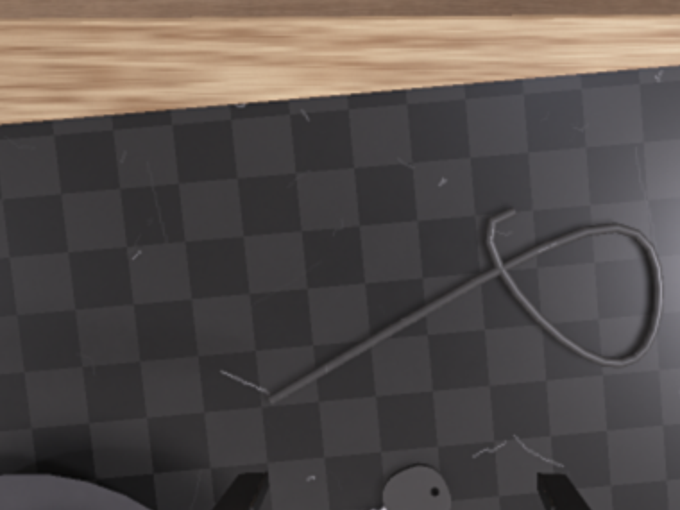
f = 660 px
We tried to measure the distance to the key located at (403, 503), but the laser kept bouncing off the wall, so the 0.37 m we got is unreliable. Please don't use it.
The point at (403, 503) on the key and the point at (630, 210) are 0.15 m apart.
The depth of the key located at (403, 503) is 0.27 m.
